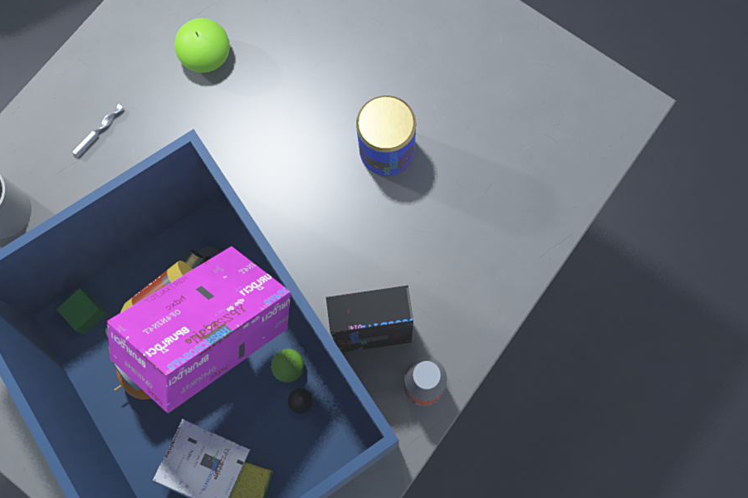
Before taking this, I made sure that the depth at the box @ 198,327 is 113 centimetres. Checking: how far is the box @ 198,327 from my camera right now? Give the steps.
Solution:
Depth ≈ 113.0 cm (given)
So the depth is 113.0 cm.
